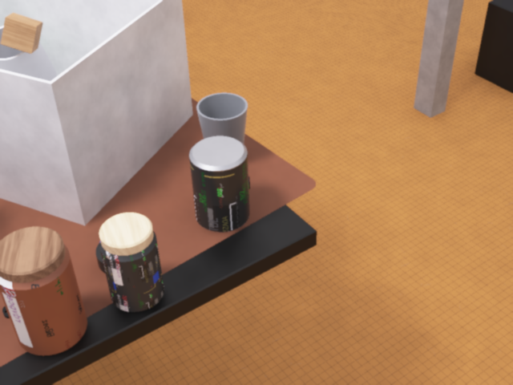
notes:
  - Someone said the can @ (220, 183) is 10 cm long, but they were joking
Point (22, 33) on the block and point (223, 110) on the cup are 30.4 cm apart.
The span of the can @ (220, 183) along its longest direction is 12.5 cm.
